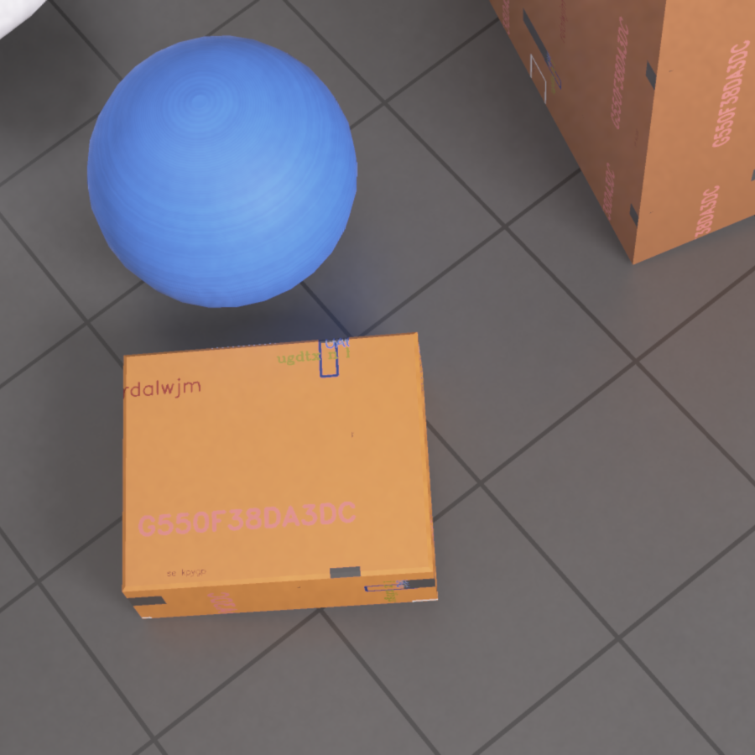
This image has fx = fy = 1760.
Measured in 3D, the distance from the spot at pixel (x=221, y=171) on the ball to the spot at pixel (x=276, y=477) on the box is 6.1 cm.
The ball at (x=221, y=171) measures 5.5 cm across.
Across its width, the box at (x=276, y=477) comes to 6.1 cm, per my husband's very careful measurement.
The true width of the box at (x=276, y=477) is 6.1 cm.
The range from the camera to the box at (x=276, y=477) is 34.9 cm.
